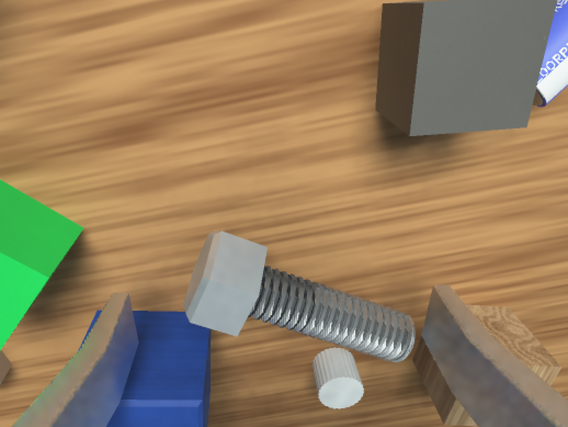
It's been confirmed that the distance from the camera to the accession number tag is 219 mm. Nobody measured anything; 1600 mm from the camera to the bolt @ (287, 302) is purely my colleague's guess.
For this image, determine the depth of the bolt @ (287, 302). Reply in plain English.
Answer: 141 mm from the camera.
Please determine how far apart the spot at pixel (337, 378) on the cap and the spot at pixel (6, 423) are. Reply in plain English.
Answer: About 158 mm, straight-line.
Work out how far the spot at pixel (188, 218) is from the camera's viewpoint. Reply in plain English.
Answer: Somewhere near 149 mm.
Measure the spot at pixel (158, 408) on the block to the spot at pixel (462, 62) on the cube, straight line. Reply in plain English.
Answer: Straight line: 130 mm.
